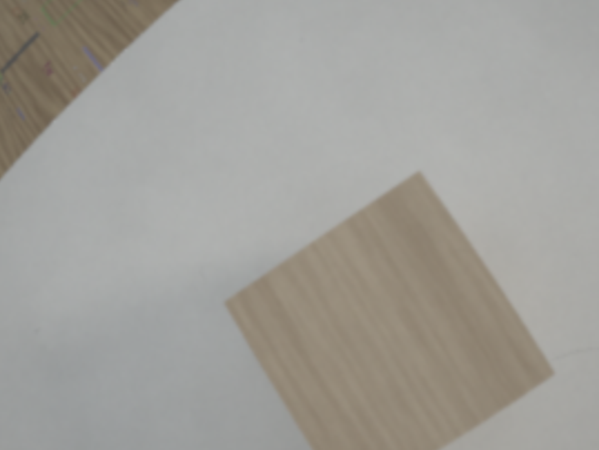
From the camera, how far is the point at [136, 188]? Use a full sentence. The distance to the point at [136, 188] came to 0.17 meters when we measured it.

The point at [136, 188] has a depth from the camera of 0.17 meters.

